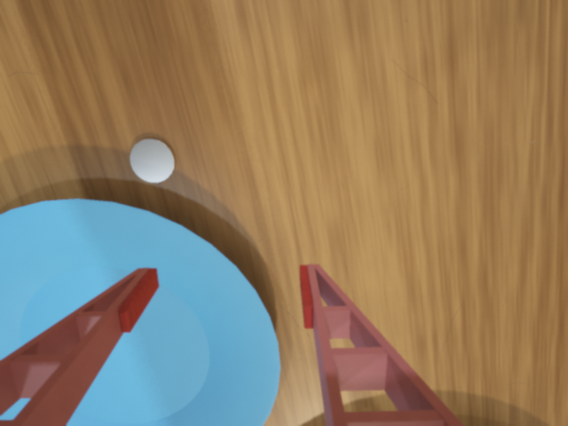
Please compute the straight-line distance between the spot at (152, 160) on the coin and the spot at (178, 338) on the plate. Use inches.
4.3 inches

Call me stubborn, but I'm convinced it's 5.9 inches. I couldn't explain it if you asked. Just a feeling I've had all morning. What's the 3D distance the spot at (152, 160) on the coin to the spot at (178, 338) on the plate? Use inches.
4.3 inches

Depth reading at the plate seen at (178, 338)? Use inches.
9 inches

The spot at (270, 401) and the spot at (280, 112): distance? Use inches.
6.6 inches

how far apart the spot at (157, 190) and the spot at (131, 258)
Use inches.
1.6 inches

